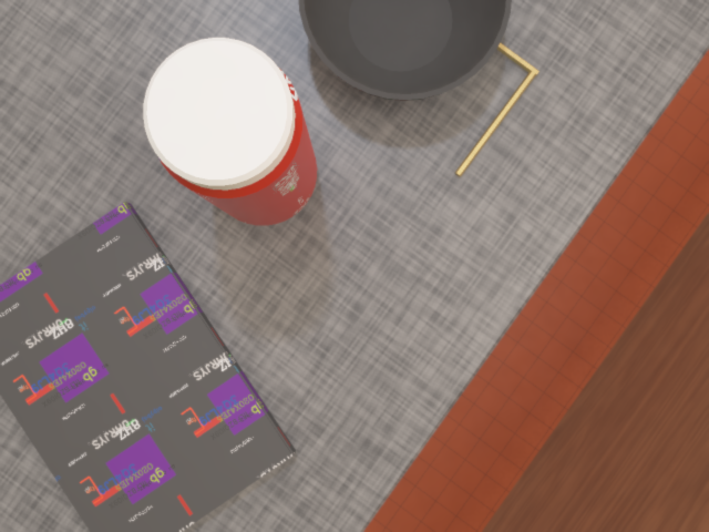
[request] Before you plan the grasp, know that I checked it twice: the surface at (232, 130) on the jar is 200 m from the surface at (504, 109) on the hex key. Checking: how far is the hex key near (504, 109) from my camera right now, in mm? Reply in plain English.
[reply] Roughly 417 mm from the viewpoint.
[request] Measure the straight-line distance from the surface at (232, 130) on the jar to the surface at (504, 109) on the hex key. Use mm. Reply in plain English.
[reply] It looks closer to 199 mm, so I'd double-check that 200 m.
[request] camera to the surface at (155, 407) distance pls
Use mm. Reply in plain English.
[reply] Somewhere near 403 mm.
